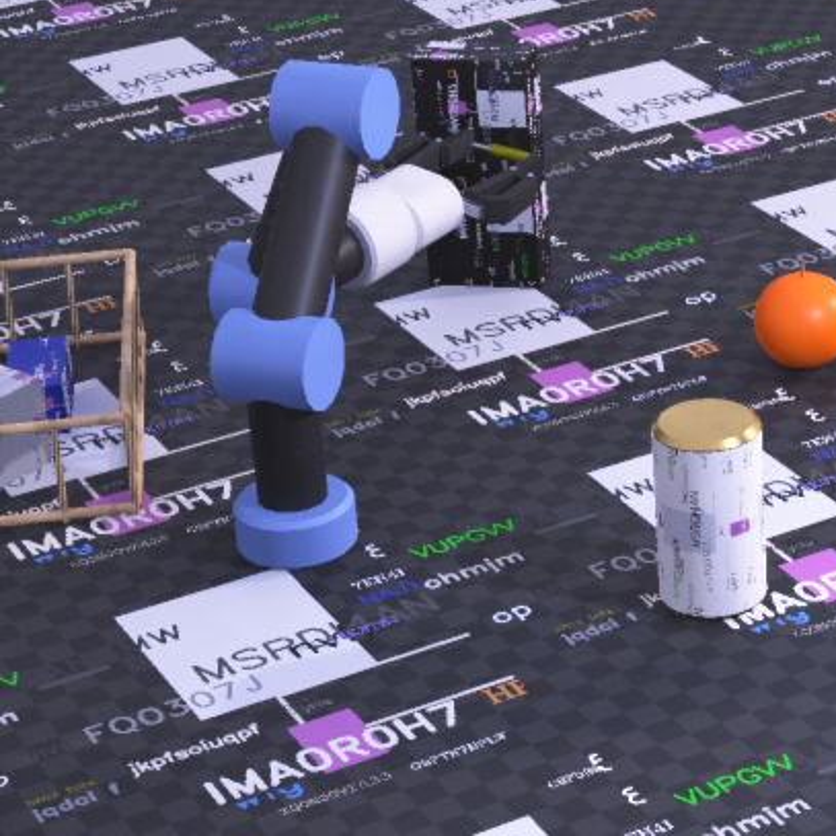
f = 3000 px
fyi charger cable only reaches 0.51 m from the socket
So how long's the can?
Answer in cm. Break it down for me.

Distance from the camera ≈ 181.4 cm
Opposite edges: (705, 399), (713, 618)
Span in the image = √((713 - 705)² + (618 - 399)²) = 219 px
True span = distance from the camera · span in the image / focal length = 181.4 · 219 / 3000 = 13.2 cm
